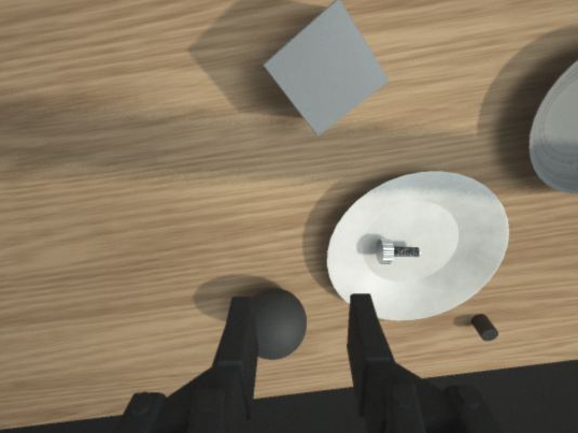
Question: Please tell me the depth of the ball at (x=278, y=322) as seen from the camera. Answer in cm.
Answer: 29

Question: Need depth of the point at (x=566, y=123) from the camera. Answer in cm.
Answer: 25.7

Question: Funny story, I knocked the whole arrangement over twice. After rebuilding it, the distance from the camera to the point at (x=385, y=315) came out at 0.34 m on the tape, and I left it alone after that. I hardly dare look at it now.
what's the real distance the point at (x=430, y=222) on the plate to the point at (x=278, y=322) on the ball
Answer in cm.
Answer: 17

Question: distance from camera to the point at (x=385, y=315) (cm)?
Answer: 34

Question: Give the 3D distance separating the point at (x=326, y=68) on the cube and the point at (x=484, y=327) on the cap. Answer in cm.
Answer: 32.9

